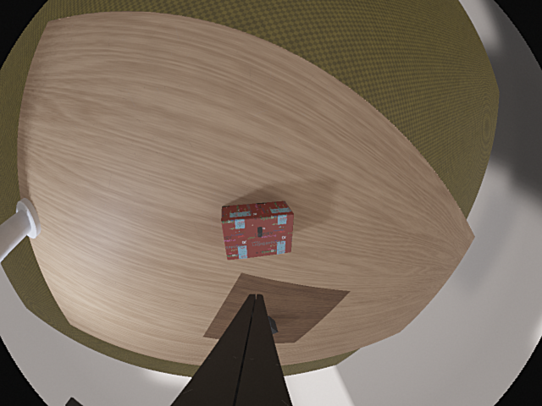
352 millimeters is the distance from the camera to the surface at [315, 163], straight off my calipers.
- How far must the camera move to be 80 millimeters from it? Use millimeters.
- 272 millimeters
